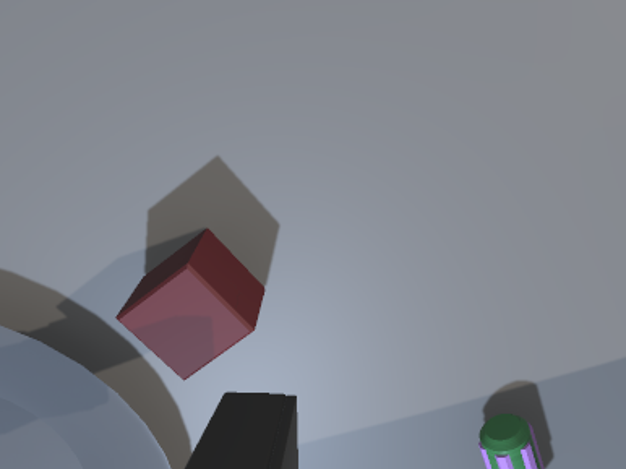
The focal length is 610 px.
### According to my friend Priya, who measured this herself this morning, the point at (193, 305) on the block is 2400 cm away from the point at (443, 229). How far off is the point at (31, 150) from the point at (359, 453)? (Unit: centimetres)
Just about 17.6 cm.

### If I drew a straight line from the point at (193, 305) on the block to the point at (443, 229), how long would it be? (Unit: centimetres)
It looks closer to 9.3 cm, so I'd double-check that 2400 cm.

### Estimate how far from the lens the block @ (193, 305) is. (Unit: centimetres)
The depth is 20.6 cm.

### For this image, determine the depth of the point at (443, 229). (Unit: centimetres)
About 22.6 cm from the camera.

